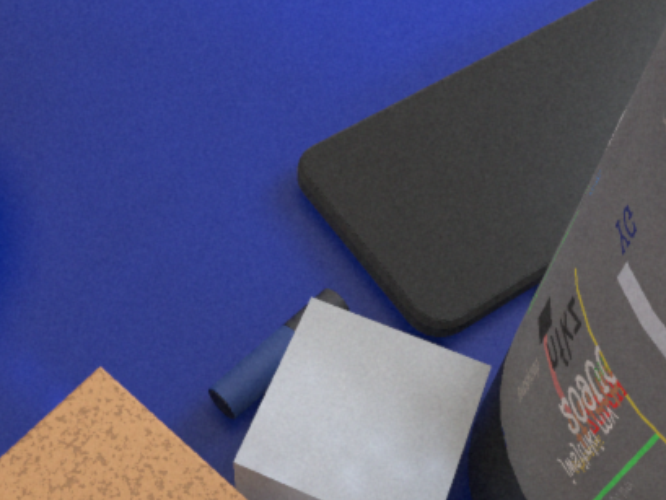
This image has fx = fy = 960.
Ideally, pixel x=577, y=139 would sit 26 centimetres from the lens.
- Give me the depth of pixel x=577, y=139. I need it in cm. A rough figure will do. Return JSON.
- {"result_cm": 30}
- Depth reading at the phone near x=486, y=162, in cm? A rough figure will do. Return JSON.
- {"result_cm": 29}
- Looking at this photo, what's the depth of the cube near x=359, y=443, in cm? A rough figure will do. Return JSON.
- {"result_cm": 21}
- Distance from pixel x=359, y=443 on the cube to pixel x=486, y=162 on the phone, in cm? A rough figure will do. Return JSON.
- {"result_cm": 12}
